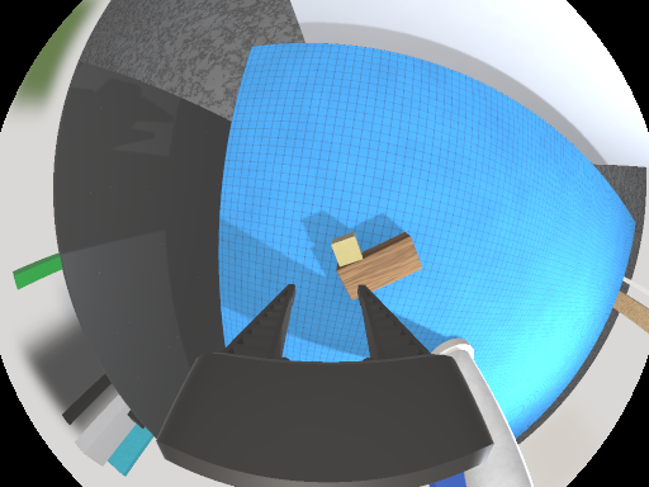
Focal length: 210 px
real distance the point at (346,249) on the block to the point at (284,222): 9 centimeters
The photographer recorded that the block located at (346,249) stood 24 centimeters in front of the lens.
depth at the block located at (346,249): 24 centimeters
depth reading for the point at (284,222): 27 centimeters
